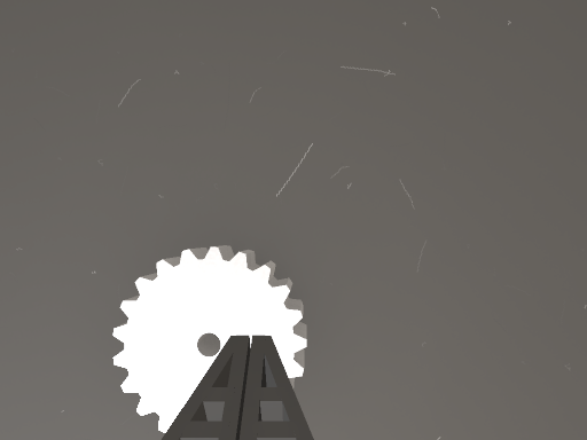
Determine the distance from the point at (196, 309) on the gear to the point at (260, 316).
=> 1.7 centimetres
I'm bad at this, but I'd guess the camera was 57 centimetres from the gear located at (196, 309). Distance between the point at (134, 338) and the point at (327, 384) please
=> 5.8 centimetres
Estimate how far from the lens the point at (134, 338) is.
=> 11.7 centimetres
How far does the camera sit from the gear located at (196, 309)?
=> 11.7 centimetres
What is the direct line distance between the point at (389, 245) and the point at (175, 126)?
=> 7.6 centimetres
